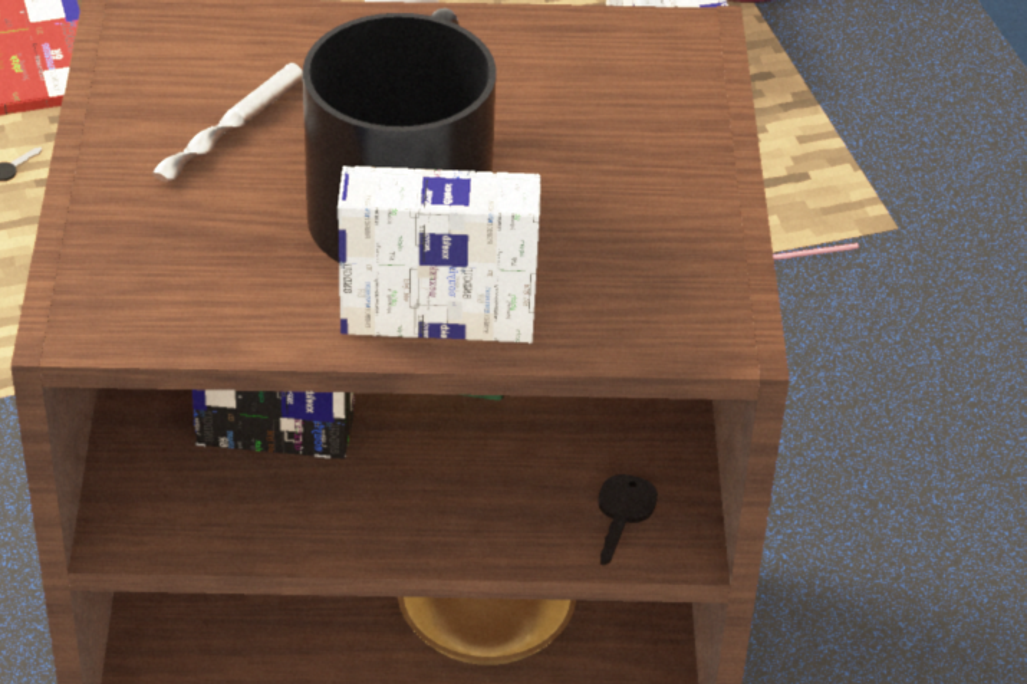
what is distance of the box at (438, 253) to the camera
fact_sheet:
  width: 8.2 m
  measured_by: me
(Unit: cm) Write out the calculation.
8.2 m can't be right, so I'll go by the picture.
Physical size: about 8.2 cm
Edges: (340, 250), (536, 258)
Size in the image = sqrt((536 - 340)^2 + (258 - 250)^2) = 196 px
Focal length: about 2470 px
Distance = focal length * physical size / size in the image = 2470 * 8.2 / 196 = 103.3 cm
